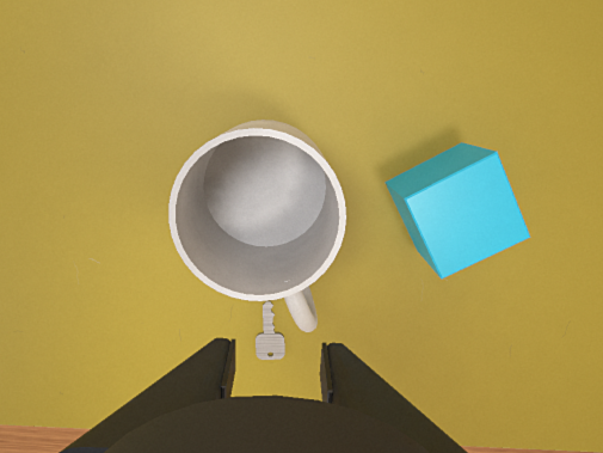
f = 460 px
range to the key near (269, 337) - 313 mm
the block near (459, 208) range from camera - 244 mm
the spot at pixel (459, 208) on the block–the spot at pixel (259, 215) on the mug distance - 117 mm
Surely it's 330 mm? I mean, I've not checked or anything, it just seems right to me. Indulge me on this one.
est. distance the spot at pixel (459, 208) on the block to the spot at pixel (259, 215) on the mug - 117 mm
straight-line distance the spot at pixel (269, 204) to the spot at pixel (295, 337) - 96 mm
